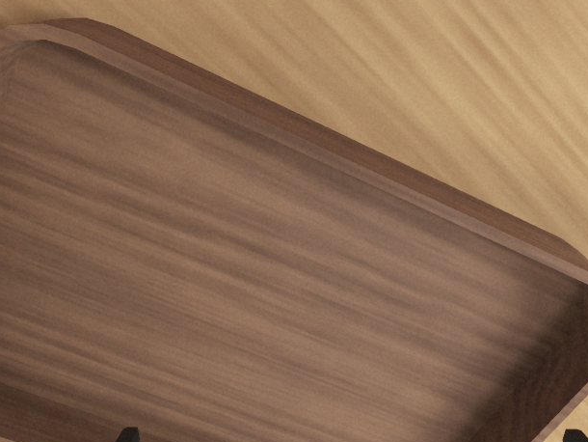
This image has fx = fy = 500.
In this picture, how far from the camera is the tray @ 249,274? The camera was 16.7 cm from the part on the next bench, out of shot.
15.5 cm

